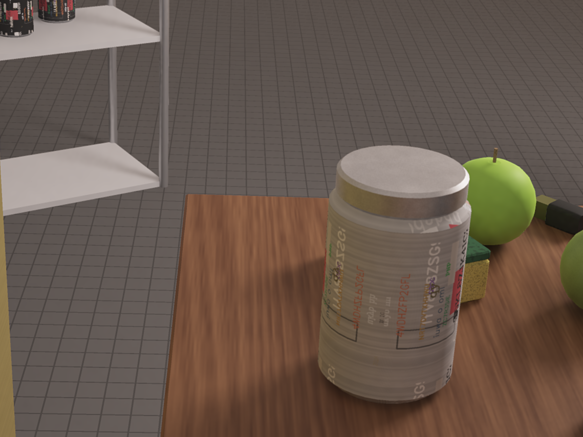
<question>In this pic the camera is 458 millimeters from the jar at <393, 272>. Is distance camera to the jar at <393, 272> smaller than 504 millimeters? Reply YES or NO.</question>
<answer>YES</answer>
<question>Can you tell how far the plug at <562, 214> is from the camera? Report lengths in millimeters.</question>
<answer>647 millimeters</answer>
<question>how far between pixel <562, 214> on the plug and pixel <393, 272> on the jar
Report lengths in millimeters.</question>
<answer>219 millimeters</answer>
